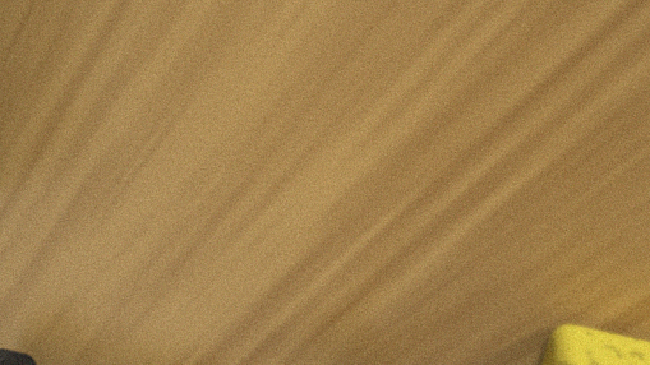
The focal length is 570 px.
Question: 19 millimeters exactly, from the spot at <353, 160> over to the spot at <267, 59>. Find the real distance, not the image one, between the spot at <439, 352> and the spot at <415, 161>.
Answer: 33 millimeters.

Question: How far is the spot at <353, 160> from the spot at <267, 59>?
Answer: 19 millimeters.

